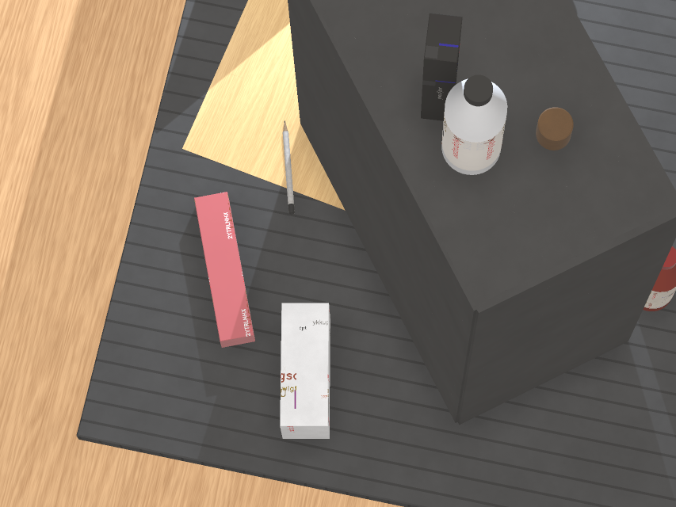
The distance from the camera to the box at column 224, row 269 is 2.98 metres.
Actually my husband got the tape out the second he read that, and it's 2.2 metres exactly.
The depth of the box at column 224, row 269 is 2.2 metres.
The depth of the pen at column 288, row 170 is 2.25 metres.
